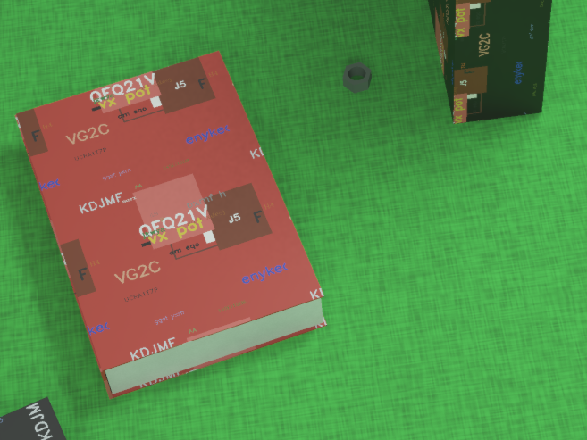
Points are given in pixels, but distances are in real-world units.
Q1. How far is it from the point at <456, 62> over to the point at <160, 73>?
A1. 180 millimeters

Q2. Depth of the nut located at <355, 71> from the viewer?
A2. 1074 millimeters

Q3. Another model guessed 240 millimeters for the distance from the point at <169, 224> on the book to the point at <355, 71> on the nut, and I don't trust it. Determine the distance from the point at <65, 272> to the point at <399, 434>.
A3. 221 millimeters

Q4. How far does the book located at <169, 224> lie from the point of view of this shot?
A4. 984 millimeters

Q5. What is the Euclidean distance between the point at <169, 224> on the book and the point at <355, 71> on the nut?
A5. 170 millimeters

